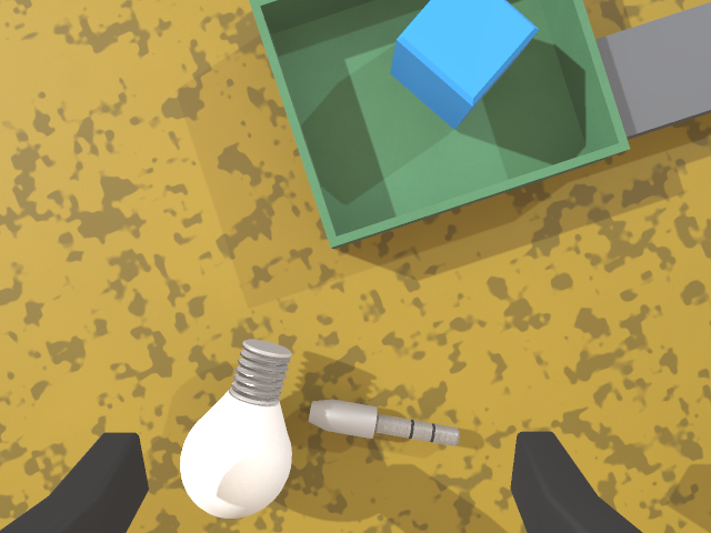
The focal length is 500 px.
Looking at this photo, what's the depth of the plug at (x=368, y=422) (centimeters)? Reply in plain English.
Relative to the camera, the plug at (x=368, y=422) sits at a depth of 17.1 cm.
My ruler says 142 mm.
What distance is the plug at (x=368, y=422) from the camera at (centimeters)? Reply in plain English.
In camera coordinates, the plug at (x=368, y=422) has a depth of 14.2 cm.
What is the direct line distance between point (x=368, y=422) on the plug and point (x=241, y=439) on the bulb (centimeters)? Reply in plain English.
The vector from point (x=368, y=422) on the plug to point (x=241, y=439) on the bulb has a length of 3.6 cm.
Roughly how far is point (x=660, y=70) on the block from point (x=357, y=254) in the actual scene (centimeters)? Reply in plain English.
From point (x=660, y=70) on the block to point (x=357, y=254) it is 9.7 cm.
